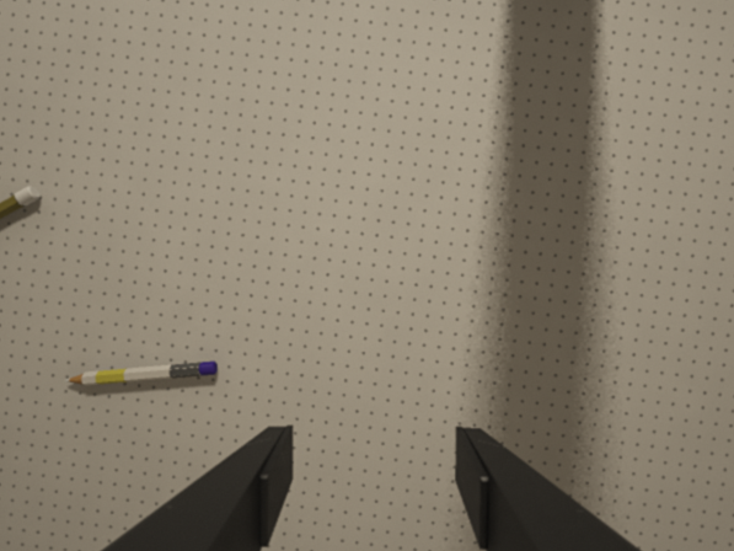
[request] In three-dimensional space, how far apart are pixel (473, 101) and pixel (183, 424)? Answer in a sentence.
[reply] A straight line from pixel (473, 101) to pixel (183, 424) would be 29.3 centimetres long.
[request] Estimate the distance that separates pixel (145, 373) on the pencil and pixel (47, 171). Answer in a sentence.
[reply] A string stretched from pixel (145, 373) on the pencil to pixel (47, 171) would measure 15.2 centimetres.
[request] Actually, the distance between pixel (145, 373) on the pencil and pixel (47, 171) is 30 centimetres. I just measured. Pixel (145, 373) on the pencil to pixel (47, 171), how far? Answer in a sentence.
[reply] As the crow flies, pixel (145, 373) on the pencil to pixel (47, 171) is 30 centimetres.
